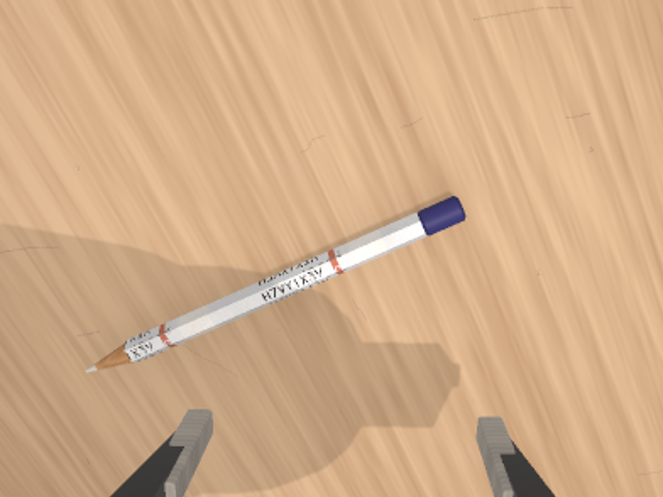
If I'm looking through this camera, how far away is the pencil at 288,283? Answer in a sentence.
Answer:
The camera depth at the pencil at 288,283 is 18.3 cm.
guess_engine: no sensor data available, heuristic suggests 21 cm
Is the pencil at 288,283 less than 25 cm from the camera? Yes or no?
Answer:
yes
